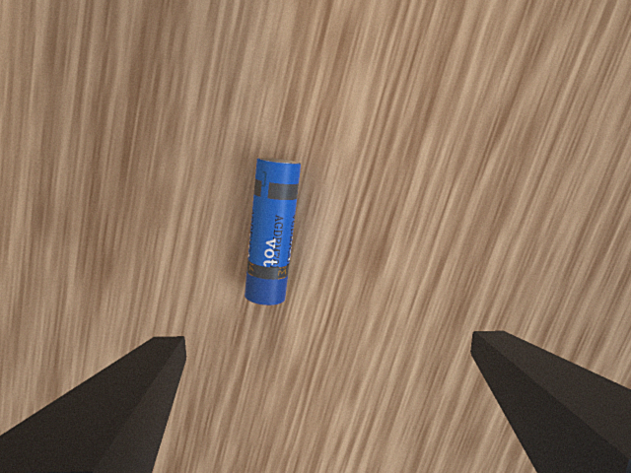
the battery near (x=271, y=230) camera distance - 20 centimetres
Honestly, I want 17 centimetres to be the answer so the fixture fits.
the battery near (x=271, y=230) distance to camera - 20 centimetres
